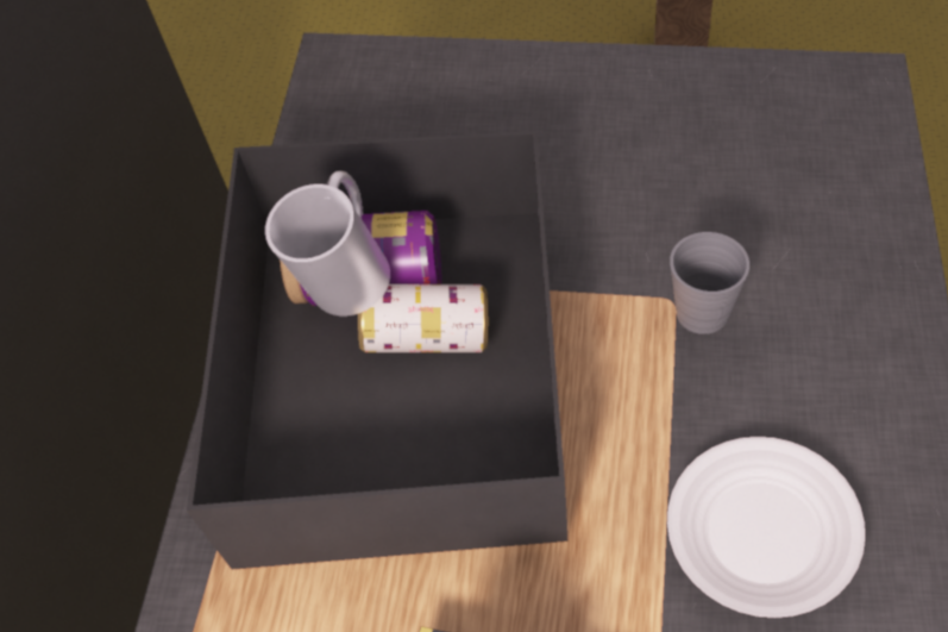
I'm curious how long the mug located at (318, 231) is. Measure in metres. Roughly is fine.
0.12 m
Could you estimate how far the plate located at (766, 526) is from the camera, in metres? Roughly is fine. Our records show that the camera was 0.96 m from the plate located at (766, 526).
0.96 m
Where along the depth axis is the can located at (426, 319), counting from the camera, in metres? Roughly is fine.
0.99 m
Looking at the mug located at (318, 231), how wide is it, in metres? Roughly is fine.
0.08 m
